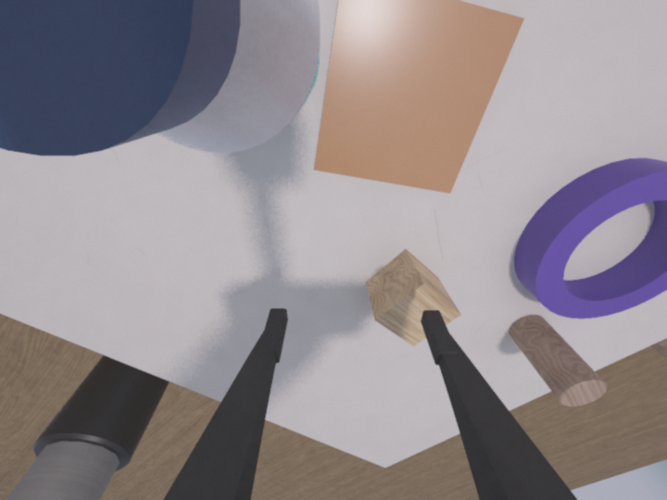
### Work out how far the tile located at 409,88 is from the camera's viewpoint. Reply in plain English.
The camera sees the tile located at 409,88 at a depth of 0.139m.

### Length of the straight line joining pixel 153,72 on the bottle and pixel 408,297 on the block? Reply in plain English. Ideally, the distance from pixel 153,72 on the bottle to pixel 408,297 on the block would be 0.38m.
In the real scene, pixel 153,72 on the bottle and pixel 408,297 on the block are separated by 0.16m, point to point.

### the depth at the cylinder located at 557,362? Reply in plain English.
Relative to the camera, the cylinder located at 557,362 sits at a depth of 0.197m.

